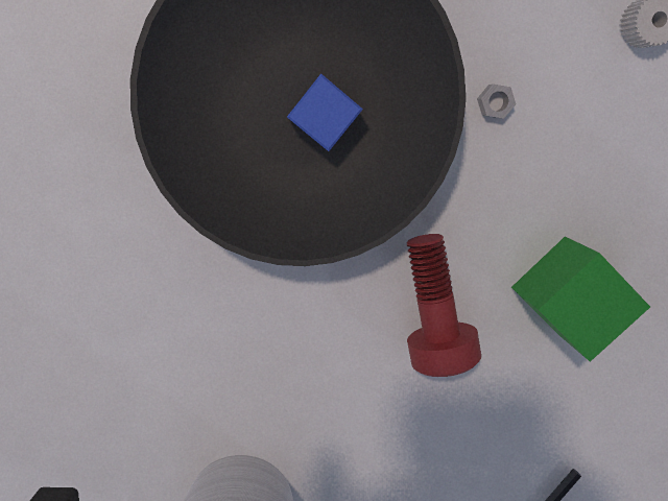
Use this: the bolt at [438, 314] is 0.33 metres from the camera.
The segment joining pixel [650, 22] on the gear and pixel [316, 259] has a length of 0.203 metres.
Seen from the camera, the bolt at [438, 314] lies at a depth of 0.33 metres.
